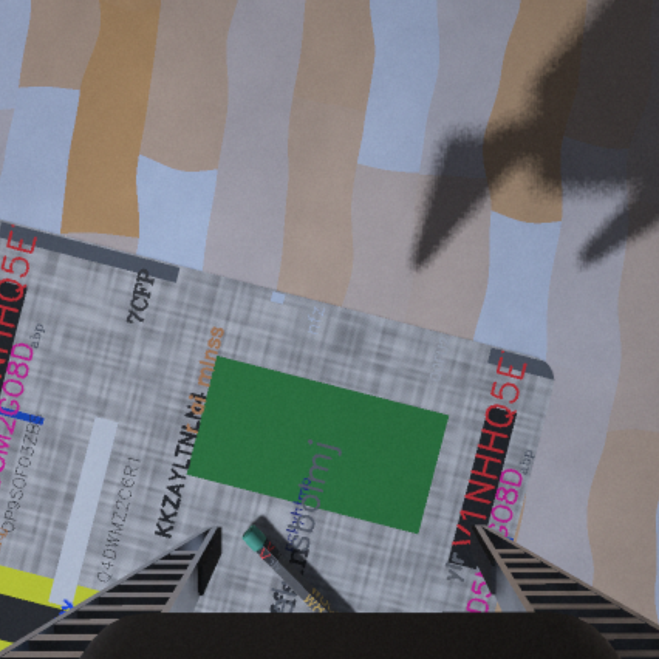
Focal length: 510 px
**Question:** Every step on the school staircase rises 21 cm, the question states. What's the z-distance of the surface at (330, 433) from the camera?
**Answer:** around 28.4 cm

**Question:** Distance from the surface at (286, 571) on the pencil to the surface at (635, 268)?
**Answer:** around 24.8 cm

